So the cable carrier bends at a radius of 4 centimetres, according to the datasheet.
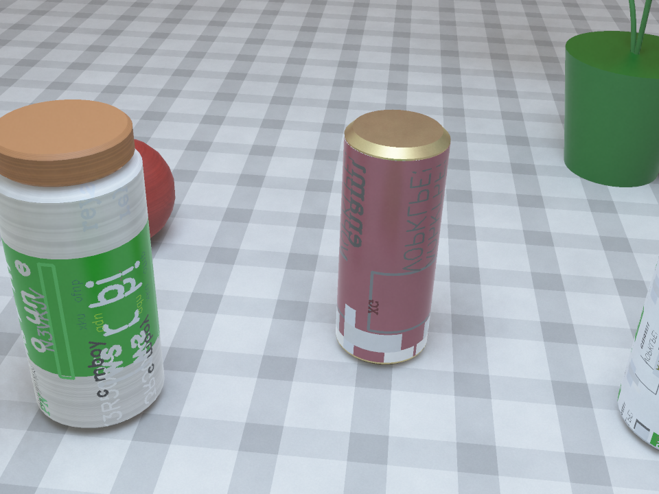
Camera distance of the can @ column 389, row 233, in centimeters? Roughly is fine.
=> 41
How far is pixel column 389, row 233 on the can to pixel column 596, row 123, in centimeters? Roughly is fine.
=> 29
